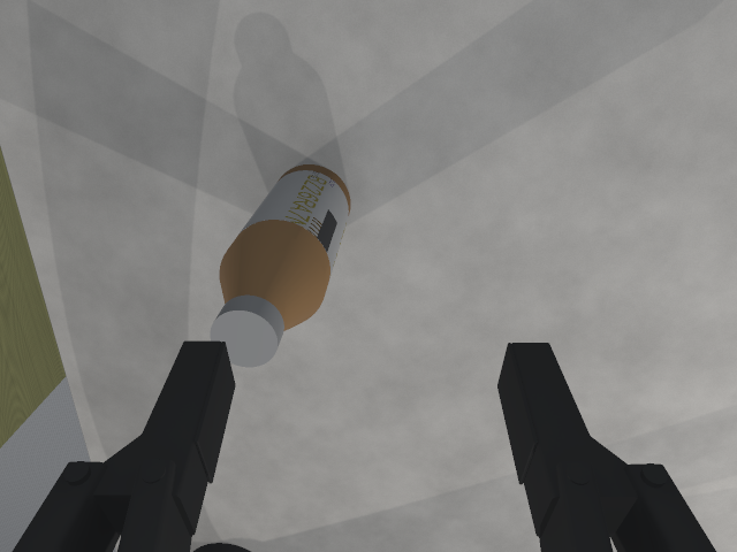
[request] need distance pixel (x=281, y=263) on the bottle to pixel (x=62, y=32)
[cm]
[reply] 24 cm
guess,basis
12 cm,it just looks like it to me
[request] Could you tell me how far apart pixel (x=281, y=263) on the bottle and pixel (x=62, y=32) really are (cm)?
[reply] 24 cm
